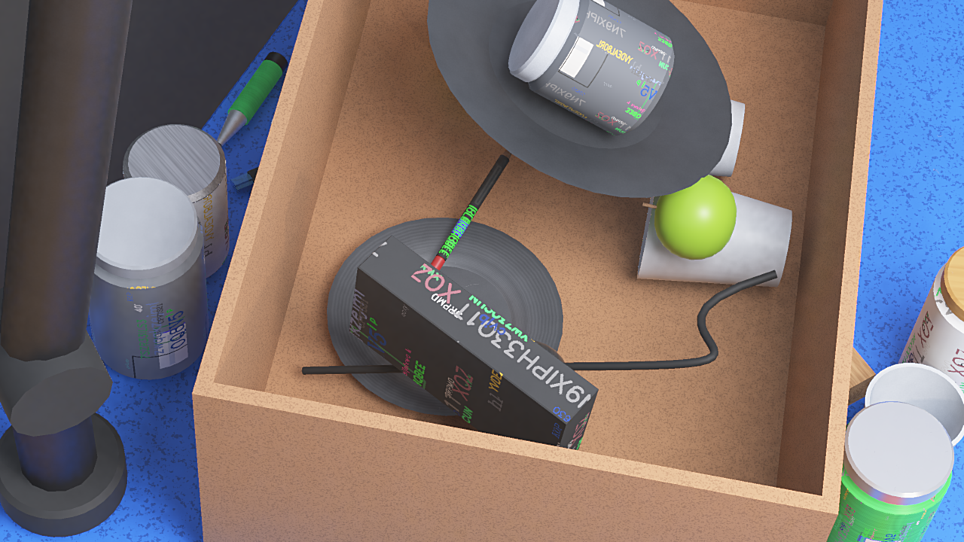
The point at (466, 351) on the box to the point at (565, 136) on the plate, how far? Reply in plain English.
Around 0.19 metres, point to point.

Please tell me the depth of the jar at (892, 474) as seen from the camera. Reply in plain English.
Depth: 1.4 metres.

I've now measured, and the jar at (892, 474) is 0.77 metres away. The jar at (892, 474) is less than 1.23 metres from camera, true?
yes

